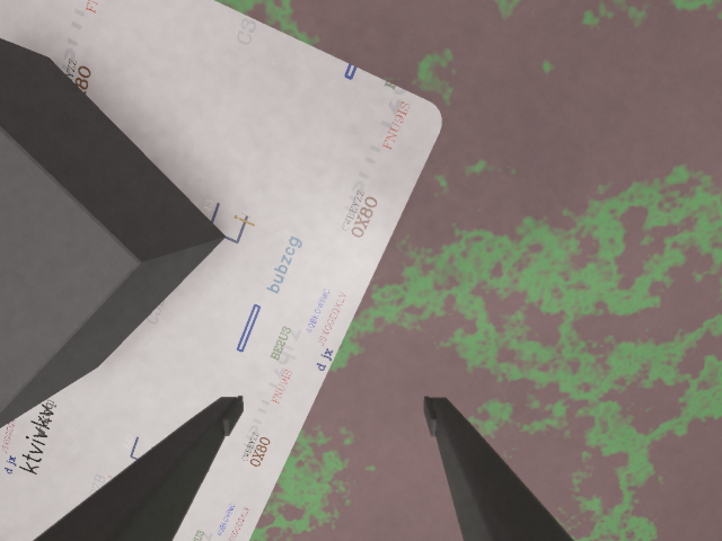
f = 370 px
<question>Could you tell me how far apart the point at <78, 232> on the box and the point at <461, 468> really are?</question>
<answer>Around 146 millimeters.</answer>
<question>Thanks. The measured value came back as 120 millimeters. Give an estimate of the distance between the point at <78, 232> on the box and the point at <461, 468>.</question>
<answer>120 millimeters.</answer>
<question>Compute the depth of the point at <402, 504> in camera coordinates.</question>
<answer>Around 199 millimeters.</answer>
